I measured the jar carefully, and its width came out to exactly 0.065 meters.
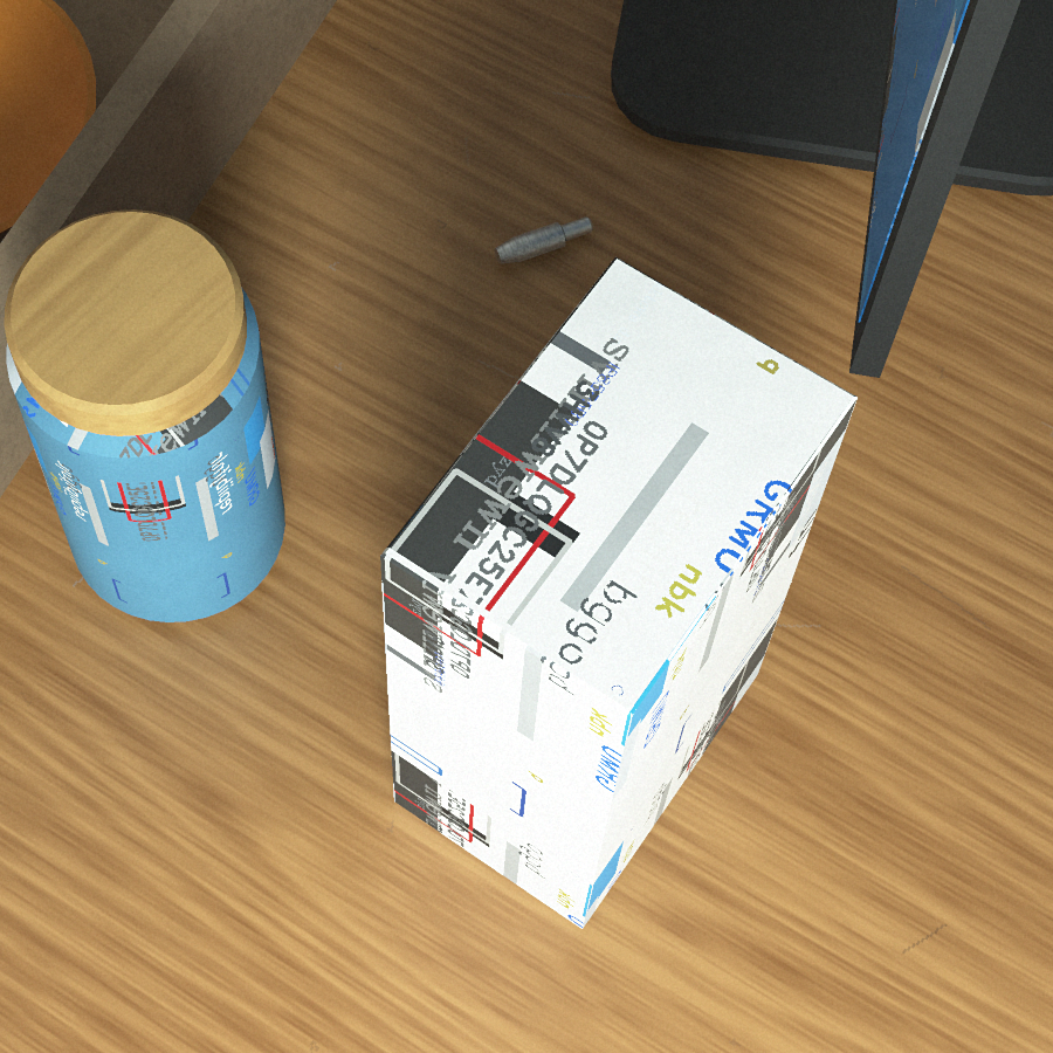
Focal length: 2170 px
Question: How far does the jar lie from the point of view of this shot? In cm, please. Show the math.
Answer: Physical size = 6.5 cm (from the question)
Endpoints: (38, 456), (264, 374)
Apparent size = √((264 - 38)² + (456 - 374)²) = 240 px
Distance = focal length · physical size / apparent size = 2170 · 6.5 / 240 = 58.8 cm
